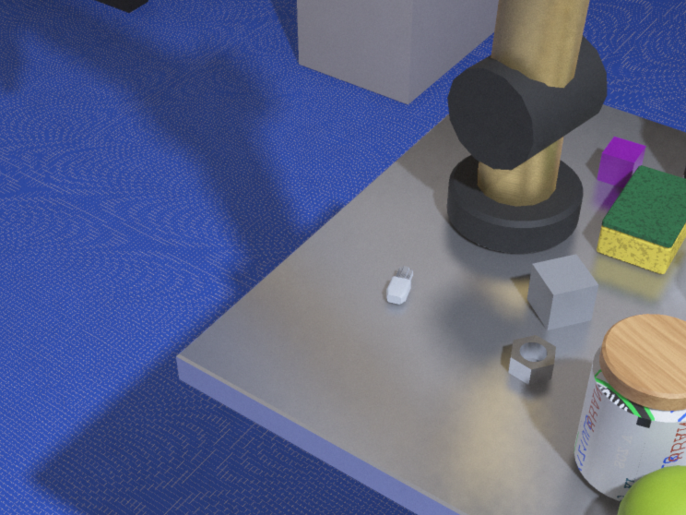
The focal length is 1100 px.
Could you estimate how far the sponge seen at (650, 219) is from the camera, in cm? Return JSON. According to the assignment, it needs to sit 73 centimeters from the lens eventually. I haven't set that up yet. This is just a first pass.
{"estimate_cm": 91.4}
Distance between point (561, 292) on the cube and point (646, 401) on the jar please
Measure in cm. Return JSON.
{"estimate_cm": 18.1}
